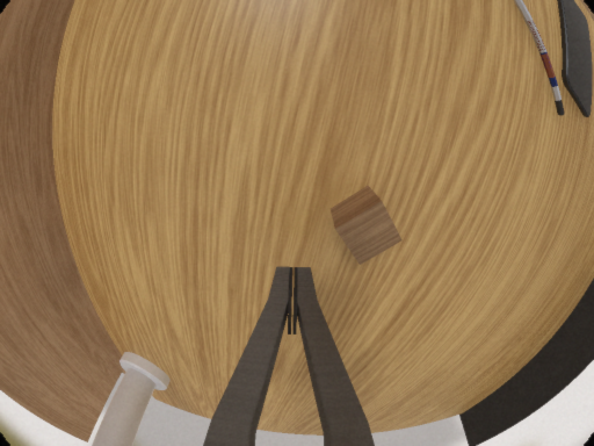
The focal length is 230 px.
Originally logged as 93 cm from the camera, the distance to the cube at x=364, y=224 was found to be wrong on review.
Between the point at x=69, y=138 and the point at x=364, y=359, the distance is 34.9 cm.
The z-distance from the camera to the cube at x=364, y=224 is 10.5 cm.
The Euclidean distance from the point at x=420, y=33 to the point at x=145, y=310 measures 31.7 cm.
